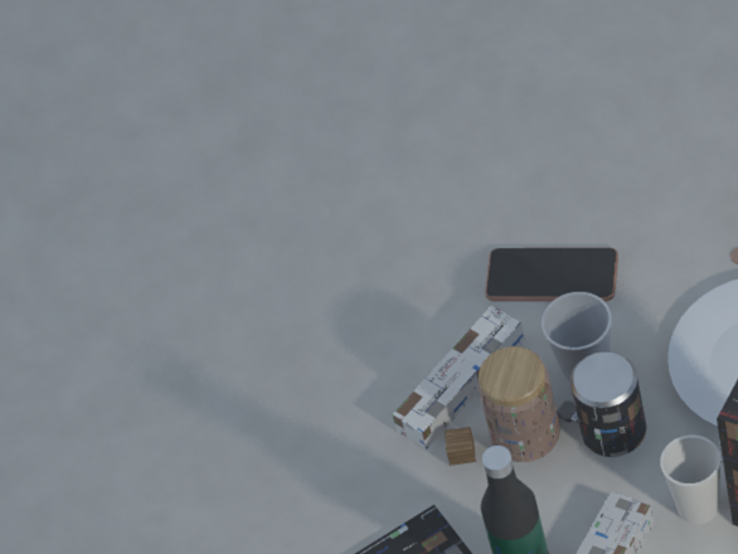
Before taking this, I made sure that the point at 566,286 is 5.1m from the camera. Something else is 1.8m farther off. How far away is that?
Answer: 6.9m
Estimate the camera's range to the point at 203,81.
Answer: 5.48m
